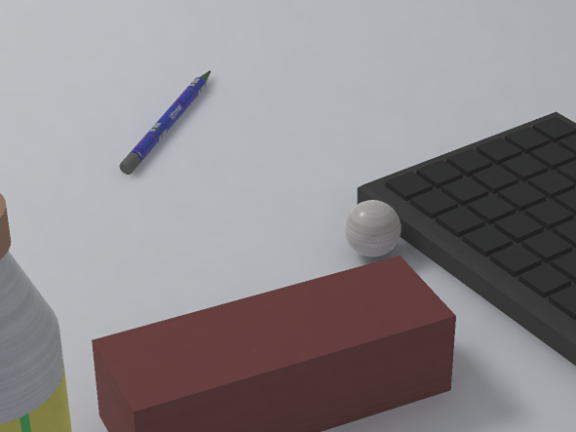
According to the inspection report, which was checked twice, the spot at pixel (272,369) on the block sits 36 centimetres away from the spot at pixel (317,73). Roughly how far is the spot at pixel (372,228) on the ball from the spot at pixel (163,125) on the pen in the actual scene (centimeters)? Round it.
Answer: approx. 18 centimetres
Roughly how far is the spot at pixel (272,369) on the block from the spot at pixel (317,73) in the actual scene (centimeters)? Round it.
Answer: 36 centimetres
